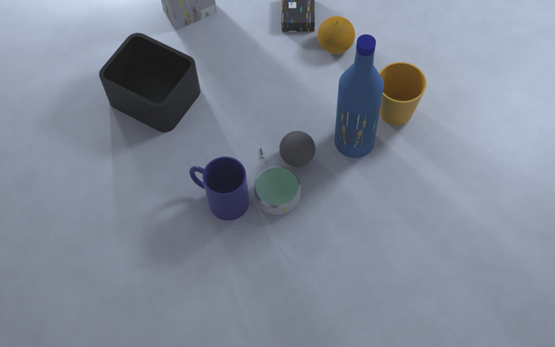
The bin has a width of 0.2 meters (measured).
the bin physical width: 0.2 meters
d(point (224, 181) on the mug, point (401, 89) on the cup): 0.4 meters
